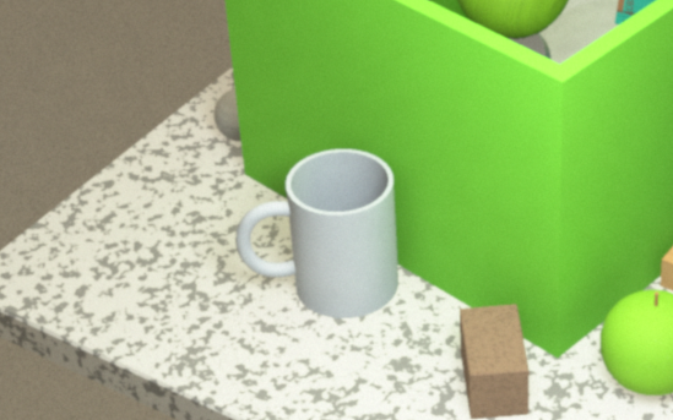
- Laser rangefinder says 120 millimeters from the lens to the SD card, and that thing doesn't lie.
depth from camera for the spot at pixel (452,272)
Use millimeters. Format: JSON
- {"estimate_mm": 1298}
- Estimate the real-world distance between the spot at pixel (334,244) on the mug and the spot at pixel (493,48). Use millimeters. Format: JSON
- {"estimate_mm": 187}
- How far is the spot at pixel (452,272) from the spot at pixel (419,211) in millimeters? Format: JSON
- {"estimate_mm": 47}
